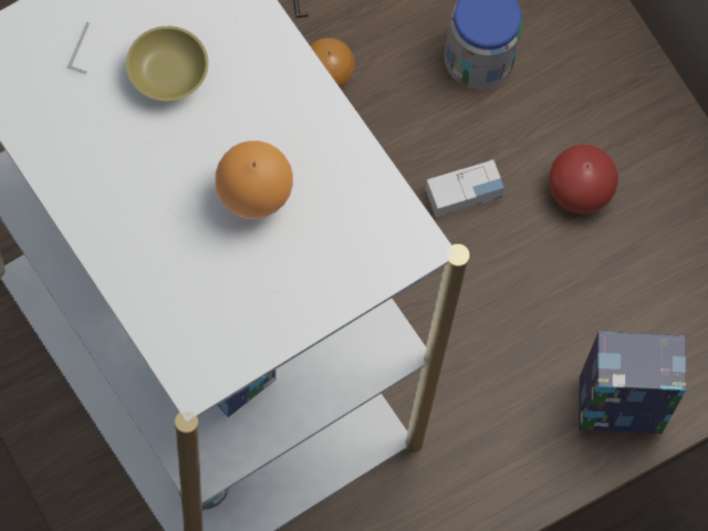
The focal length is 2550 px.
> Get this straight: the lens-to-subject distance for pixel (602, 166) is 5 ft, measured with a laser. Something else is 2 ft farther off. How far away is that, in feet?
7 ft
